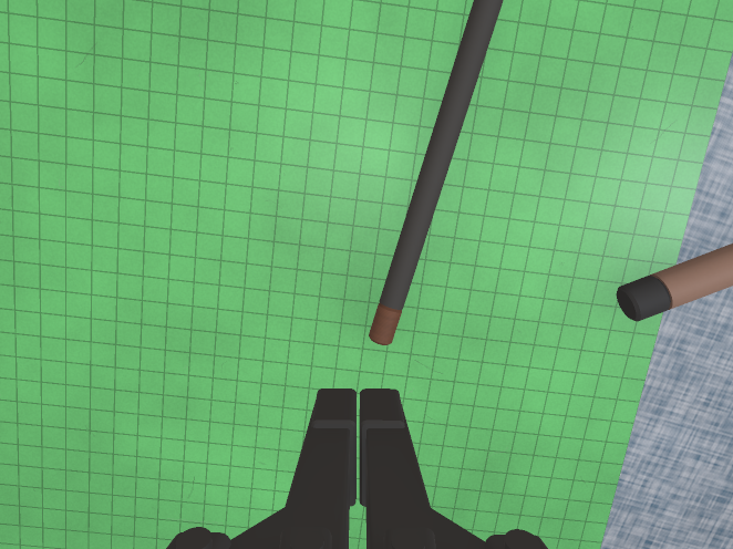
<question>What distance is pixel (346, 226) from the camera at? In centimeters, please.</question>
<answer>About 16.8 centimeters.</answer>
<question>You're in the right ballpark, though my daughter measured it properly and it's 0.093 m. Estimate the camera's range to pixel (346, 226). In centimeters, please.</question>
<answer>9.3 centimeters.</answer>
